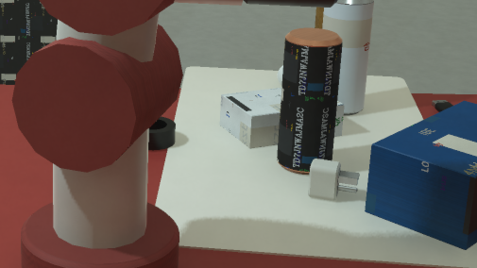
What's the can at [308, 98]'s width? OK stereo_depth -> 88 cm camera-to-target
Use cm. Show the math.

Distance = 88.0 cm, as given
Endpoints: (281, 98), (336, 103)
Apparent size = √((336 - 281)² + (103 - 98)²) = 55 px
Focal length ≈ 940 px
Actual size = distance × apparent size / focal length = 88.0 × 55 / 940 = 5.1 cm
